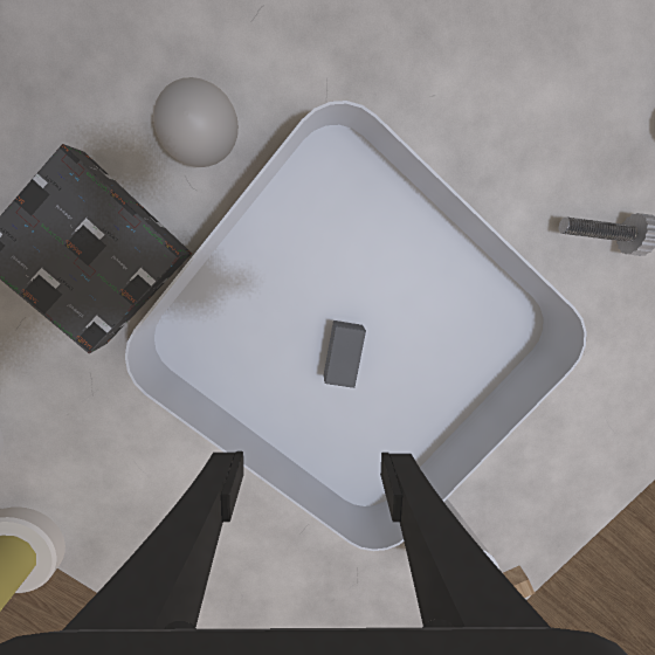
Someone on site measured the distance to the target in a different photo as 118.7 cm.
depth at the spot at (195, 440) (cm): 45.5
